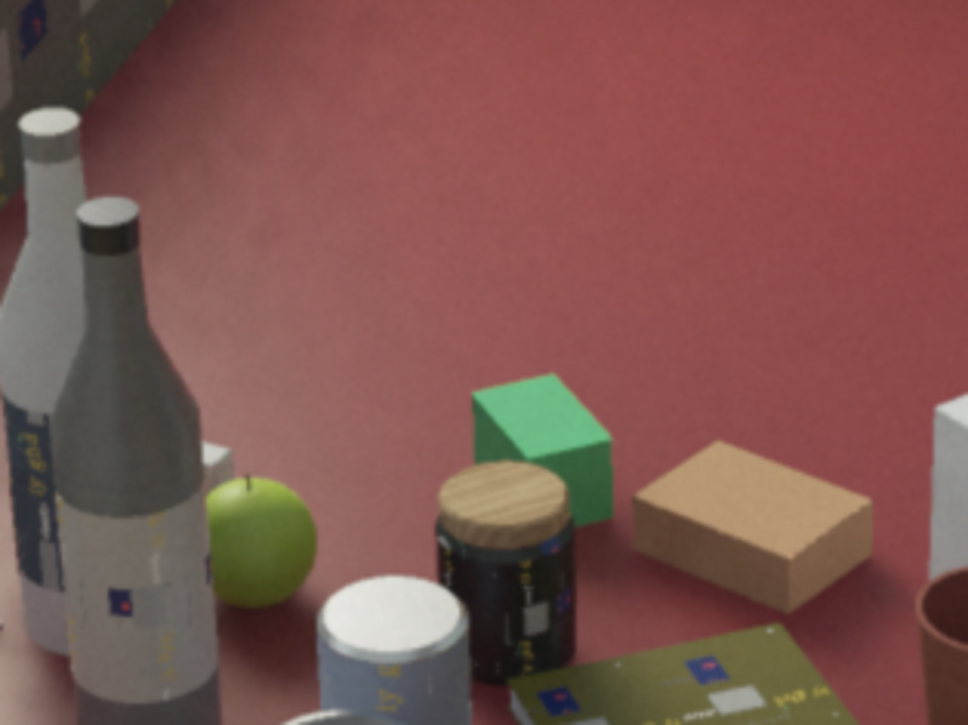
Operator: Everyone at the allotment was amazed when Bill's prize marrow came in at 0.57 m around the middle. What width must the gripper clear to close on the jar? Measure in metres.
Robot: 0.07 m
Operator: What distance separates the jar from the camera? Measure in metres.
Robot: 1.9 m
